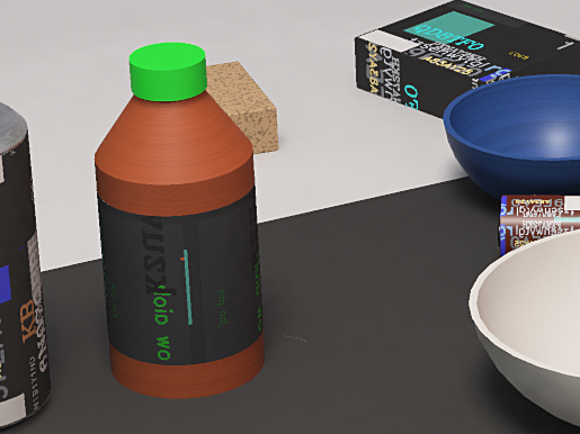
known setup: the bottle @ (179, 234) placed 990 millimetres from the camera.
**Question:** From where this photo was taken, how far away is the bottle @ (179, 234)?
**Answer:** 990 millimetres

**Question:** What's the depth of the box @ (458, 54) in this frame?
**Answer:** Roughly 1229 millimetres

